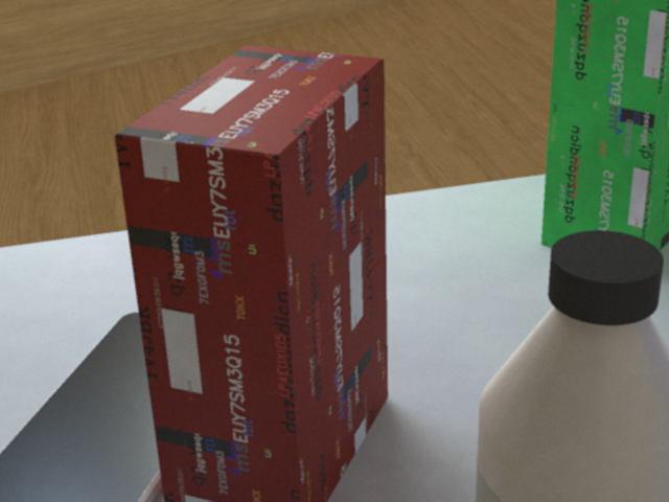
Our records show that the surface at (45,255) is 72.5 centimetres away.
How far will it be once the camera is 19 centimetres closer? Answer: That would be 53.5 centimetres.
